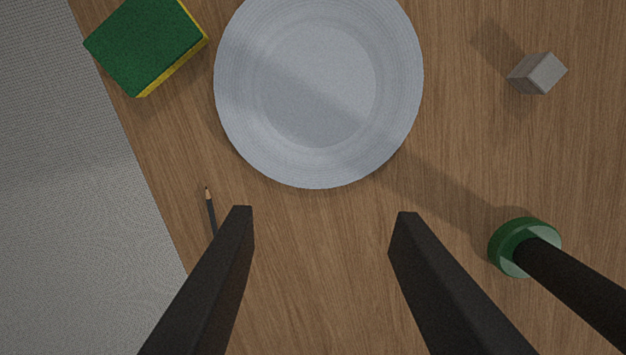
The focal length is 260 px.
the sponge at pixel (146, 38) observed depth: 244 millimetres
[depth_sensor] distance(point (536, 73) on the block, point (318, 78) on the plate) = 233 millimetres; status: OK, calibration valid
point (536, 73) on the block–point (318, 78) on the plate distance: 233 millimetres
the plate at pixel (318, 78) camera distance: 294 millimetres
